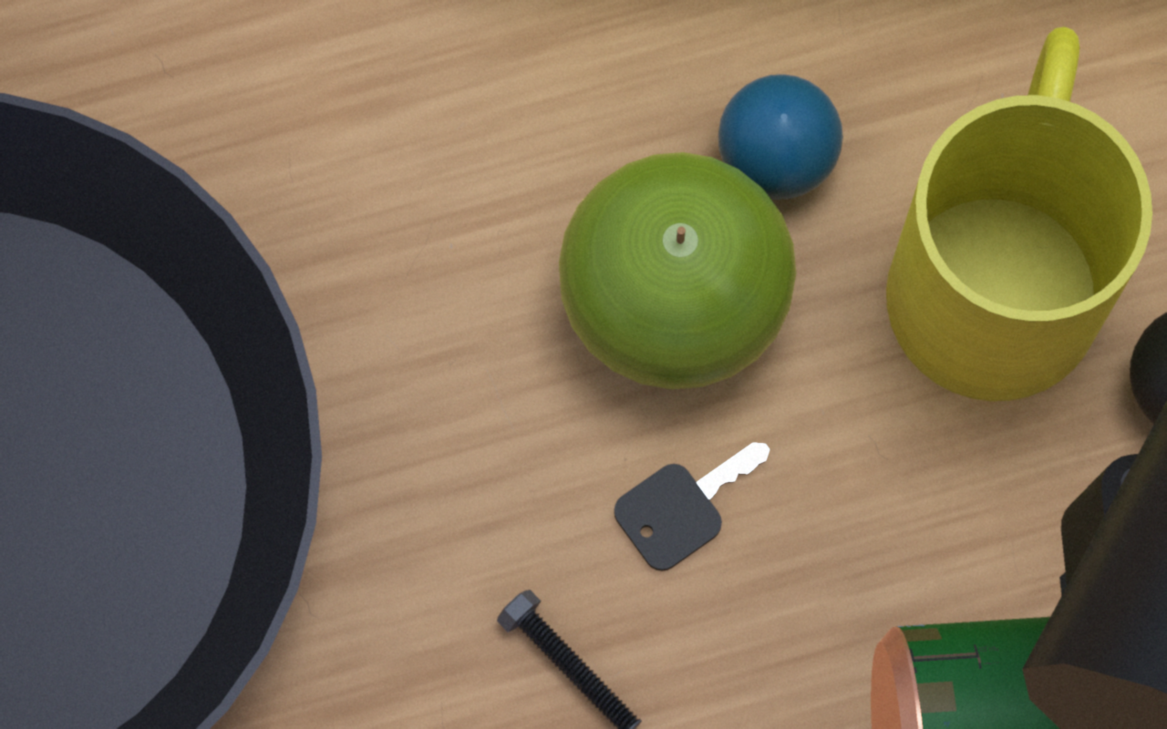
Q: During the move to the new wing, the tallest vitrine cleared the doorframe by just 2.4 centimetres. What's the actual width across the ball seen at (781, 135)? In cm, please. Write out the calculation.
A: Distance from the camera ≈ 104.8 cm
Edges: (734, 96), (831, 171)
Span in the image = √((831 - 734)² + (171 - 96)²) = 123 px
Focal length ≈ 3320 px
Actual span = distance from the camera × span in the image / focal length = 104.8 × 123 / 3320 = 3.9 cm
